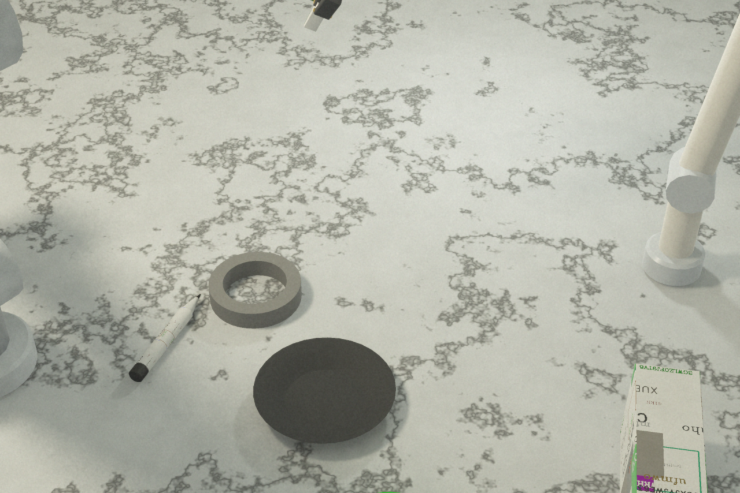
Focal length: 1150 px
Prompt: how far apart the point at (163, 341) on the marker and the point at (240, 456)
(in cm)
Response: Somewhere around 18.2 centimeters.

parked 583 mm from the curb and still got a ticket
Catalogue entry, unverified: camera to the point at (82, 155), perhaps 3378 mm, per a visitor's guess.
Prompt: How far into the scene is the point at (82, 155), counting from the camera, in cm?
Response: 160.4 centimeters.

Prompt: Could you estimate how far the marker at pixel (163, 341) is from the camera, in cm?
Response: The depth is 130.7 centimeters.

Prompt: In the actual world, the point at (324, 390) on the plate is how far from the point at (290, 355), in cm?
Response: ~5.8 centimeters

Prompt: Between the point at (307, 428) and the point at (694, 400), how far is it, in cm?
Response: My estimate is 39.7 centimeters.

